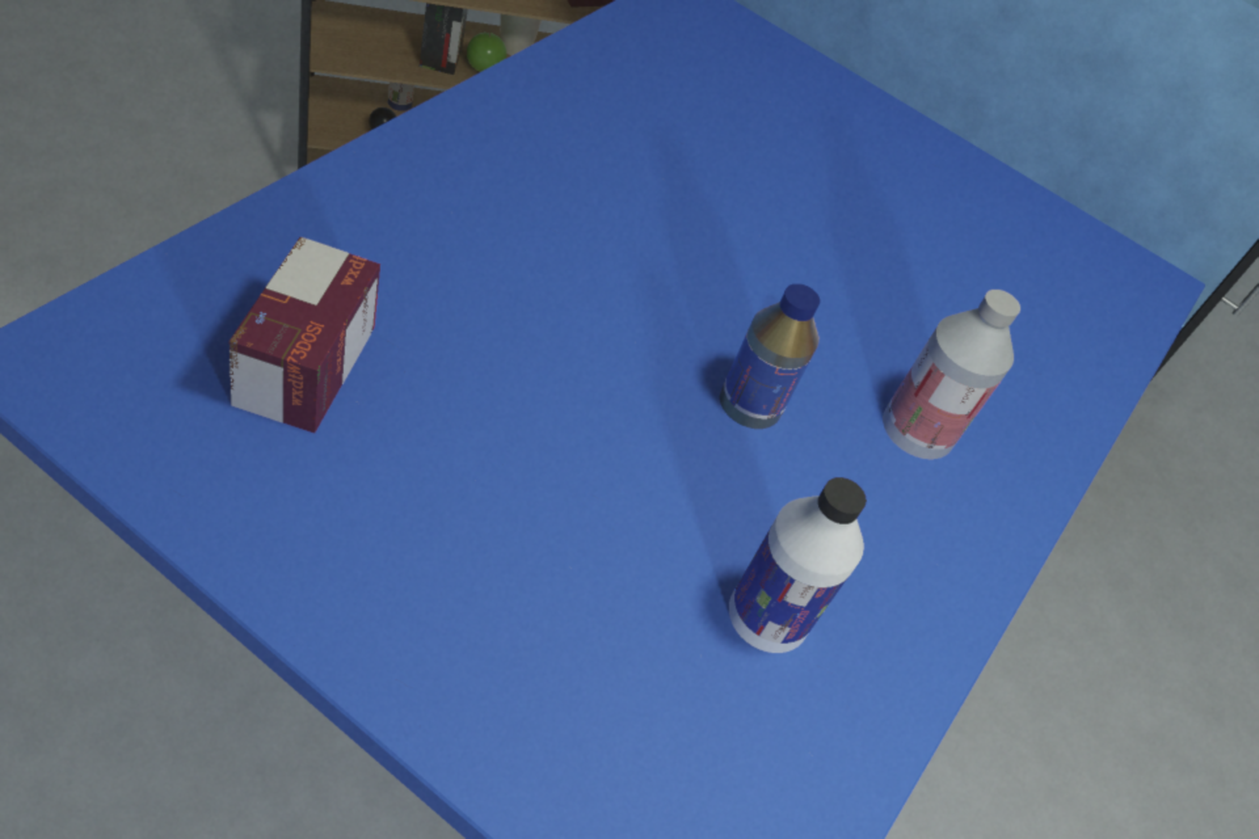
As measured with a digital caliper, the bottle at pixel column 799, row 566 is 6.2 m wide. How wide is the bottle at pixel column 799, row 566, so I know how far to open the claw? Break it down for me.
6.2 m can't be right, so I'll go by the picture.
Distance from the camera ≈ 81.8 cm
Opposite edges: (765, 538), (840, 588)
Apparent size = √((840 − 765)² + (588 − 538)²) = 90 px
Focal length ≈ 1170 px
Physical size = distance from the camera × apparent size ÷ focal length = 81.8 × 90 ÷ 1170 = 6.3 cm
